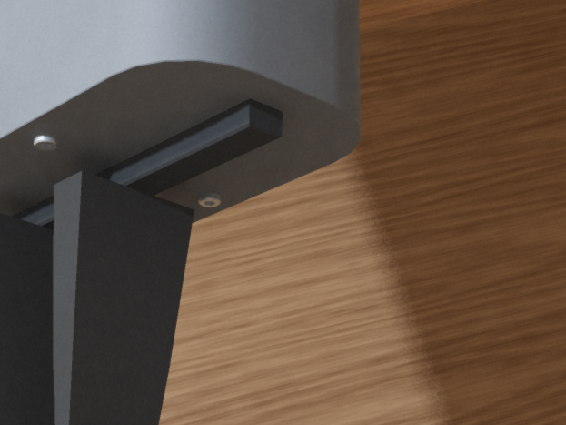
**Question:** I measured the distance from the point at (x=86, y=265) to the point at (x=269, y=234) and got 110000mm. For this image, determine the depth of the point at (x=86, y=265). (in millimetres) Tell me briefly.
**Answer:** I'd say 323mm.

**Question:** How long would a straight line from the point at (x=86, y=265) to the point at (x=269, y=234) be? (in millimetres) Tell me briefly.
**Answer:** Roughly 1267mm. The 110000mm figure must have the wrong number or unit.

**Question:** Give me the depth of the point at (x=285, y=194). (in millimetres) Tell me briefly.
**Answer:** That's 1612mm.

